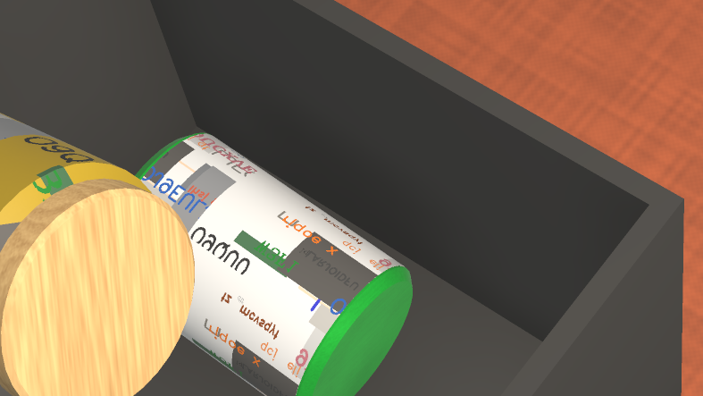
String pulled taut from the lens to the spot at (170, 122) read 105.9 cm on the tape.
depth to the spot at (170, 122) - 105.9 cm
